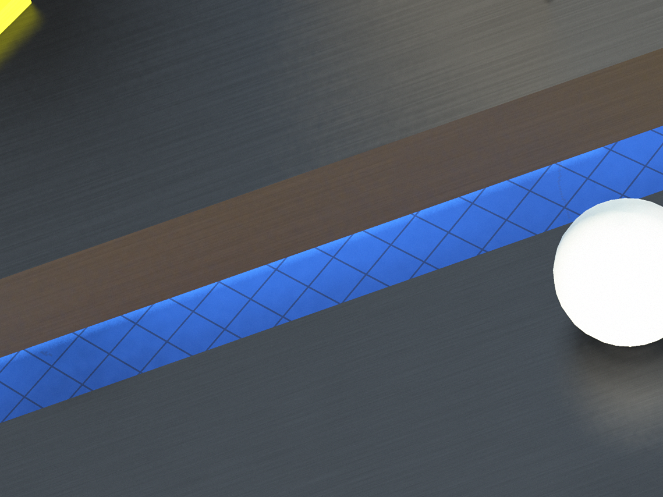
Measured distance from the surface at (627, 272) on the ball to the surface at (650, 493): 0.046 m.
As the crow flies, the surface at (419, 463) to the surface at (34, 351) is 0.105 m.
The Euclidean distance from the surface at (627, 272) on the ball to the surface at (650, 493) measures 0.046 m.
